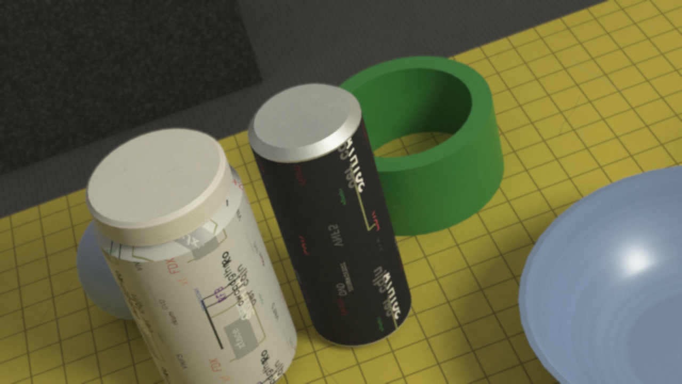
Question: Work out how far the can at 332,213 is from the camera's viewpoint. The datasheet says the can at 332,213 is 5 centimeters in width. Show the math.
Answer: Actual size ≈ 5.0 cm, as given
Edge pixels: (280, 229), (385, 201)
Size in the image = sqrt((385 - 280)^2 + (229 - 201)^2) = 109 px
Focal length ≈ 1310 px
Distance from the camera = focal length * actual size / size in the image = 1310 * 5.0 / 109 = 60.1 cm
